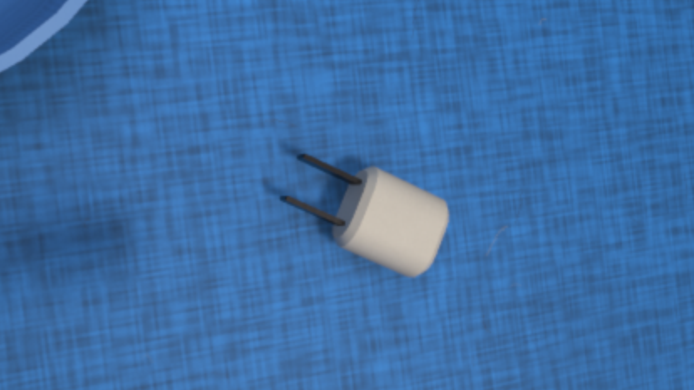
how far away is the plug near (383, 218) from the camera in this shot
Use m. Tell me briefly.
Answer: Maybe 0.202 m.
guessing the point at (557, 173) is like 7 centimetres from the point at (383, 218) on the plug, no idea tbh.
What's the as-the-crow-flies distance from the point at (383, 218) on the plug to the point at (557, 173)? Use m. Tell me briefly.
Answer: Looks like 0.073 m.
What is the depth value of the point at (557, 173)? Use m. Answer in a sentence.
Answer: I'd estimate 0.244 m.
